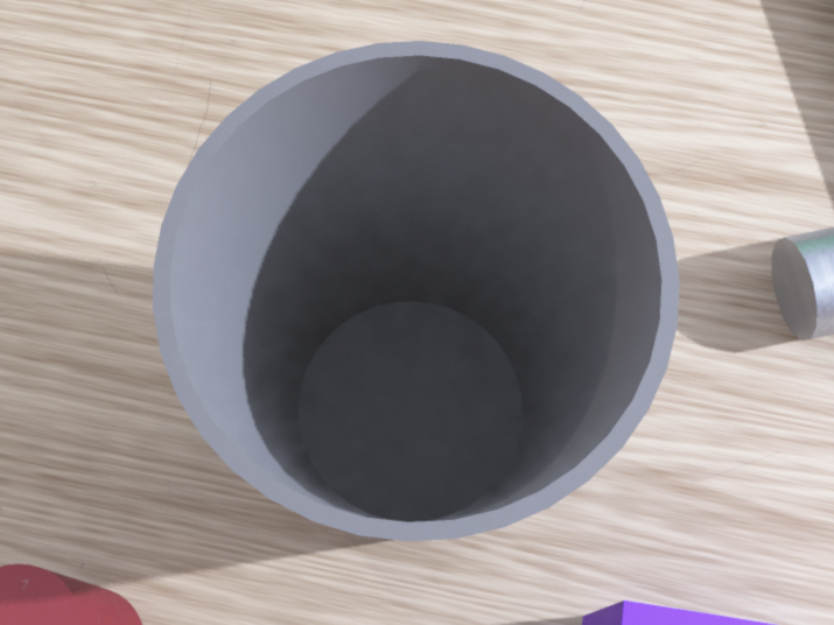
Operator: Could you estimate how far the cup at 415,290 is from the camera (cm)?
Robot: 31.4 centimetres.
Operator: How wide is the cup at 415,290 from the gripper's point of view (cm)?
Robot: 8.9 centimetres.
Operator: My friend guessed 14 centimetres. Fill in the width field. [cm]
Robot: 8.9 centimetres.
